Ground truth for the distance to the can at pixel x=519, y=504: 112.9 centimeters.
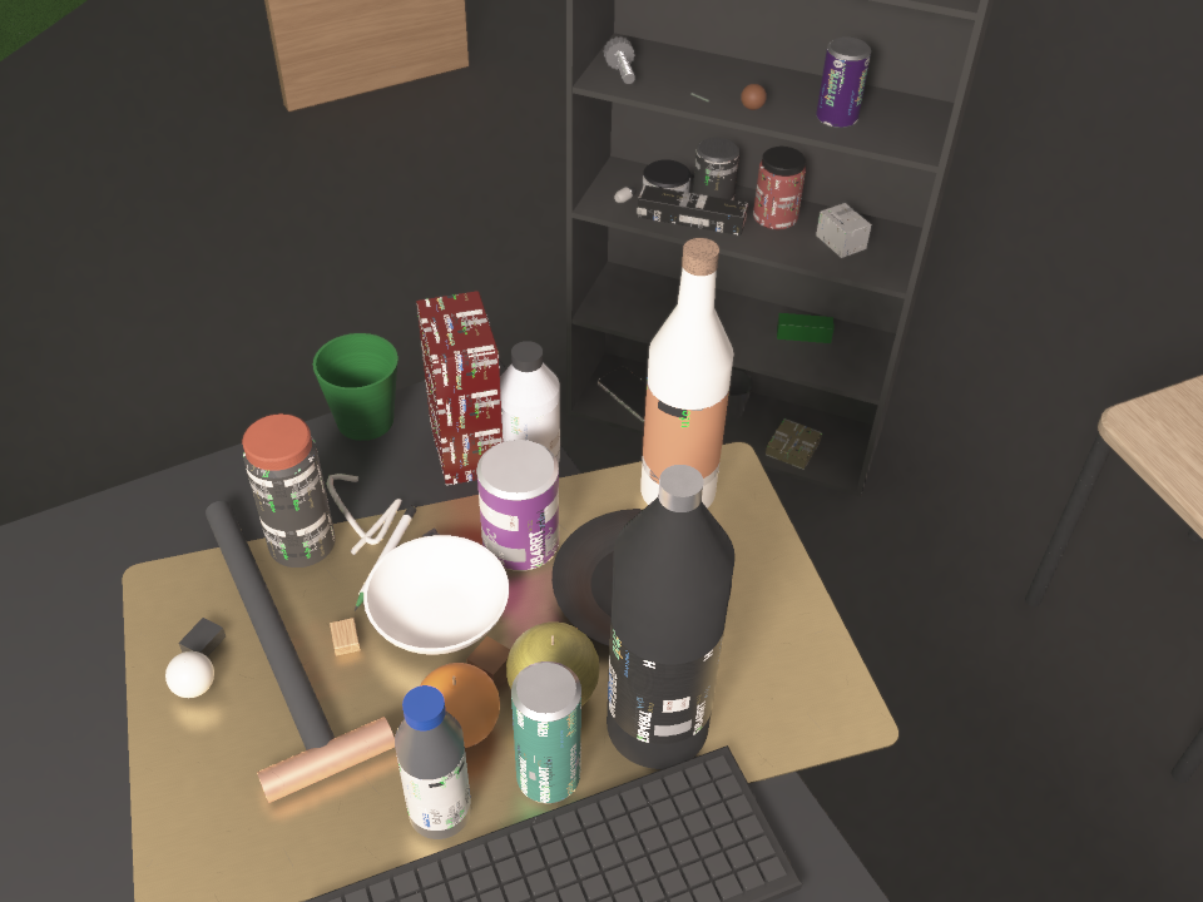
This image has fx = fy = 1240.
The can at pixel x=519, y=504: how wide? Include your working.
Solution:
Depth = 112.9 cm, as given
Edges: (480, 505), (558, 505)
Span in pixels = 558 - 480 = 78 px
Actual span = depth × span in pixels / focal length = 112.9 × 78 / 1240 = 7.1 cm
